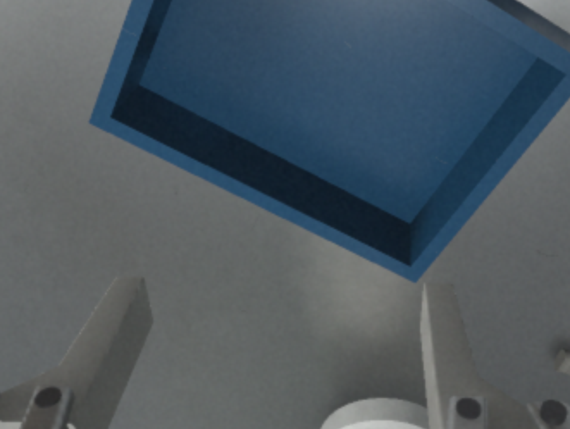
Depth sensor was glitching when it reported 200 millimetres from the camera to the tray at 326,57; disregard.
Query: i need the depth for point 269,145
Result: about 305 millimetres
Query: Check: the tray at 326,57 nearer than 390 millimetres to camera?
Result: yes
